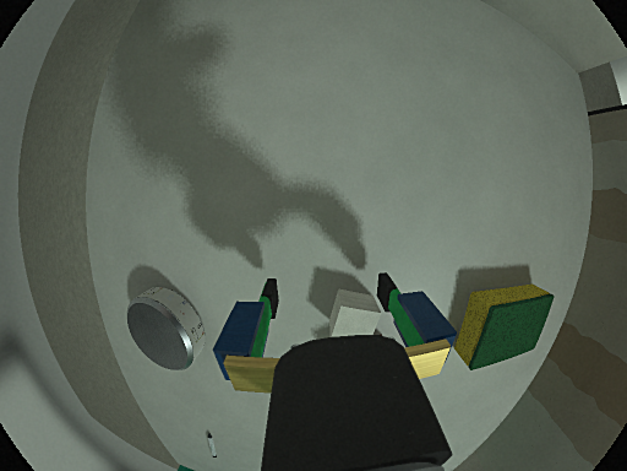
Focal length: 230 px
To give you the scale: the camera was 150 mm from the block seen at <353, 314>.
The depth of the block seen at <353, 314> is 150 mm.
